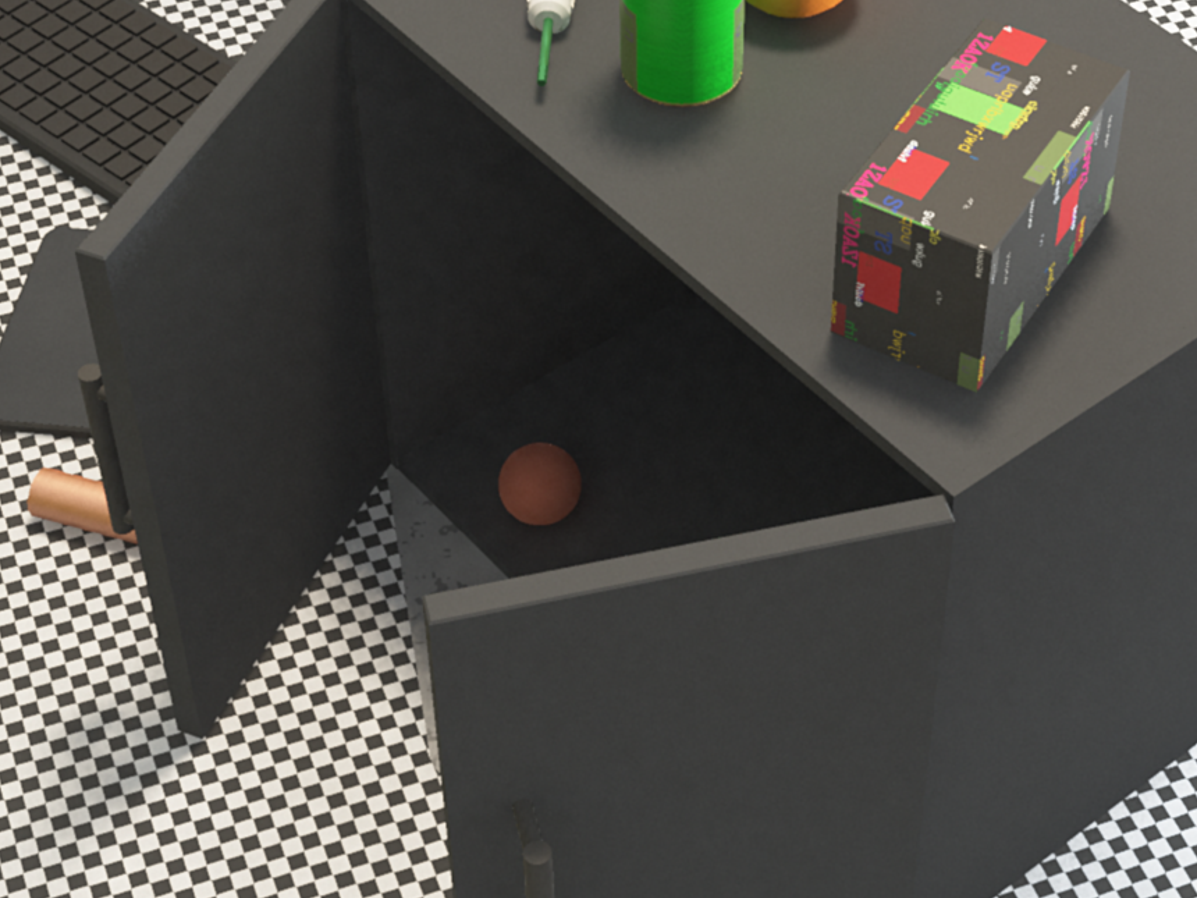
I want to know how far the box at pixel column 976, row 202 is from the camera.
102.4 centimetres
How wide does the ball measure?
4.1 centimetres
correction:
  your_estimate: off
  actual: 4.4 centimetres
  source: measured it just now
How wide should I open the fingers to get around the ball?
4.4 centimetres
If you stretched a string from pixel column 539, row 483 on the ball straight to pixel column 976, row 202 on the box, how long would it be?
46.4 centimetres
